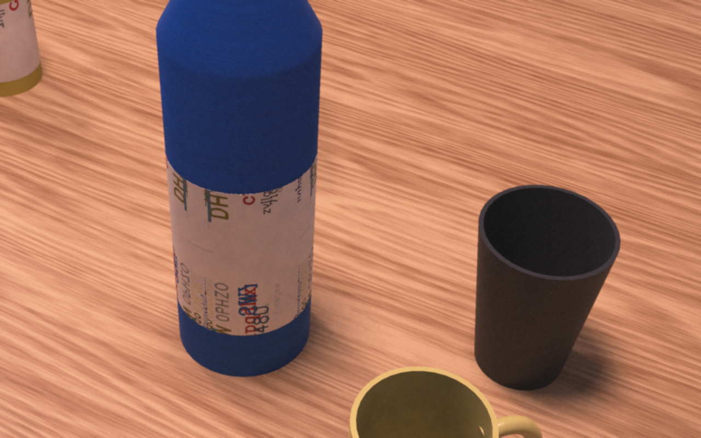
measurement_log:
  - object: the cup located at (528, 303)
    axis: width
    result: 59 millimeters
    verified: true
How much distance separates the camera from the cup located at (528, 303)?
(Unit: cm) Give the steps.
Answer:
True span = 5.9 cm (given)
Opposite edges: (477, 258), (588, 313)
Span in the image = √((588 - 477)² + (313 - 258)²) = 124 px
Focal length ≈ 1040 px
Distance = focal length · true span / span in the image = 1040 · 5.9 / 124 = 49.5 cm
